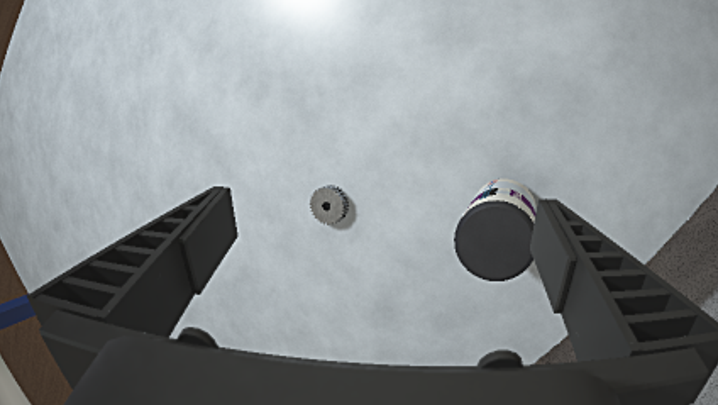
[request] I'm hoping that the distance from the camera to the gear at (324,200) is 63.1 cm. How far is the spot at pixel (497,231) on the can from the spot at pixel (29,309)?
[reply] I'd say 227.4 cm.
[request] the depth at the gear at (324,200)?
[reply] Approximately 49.1 cm.
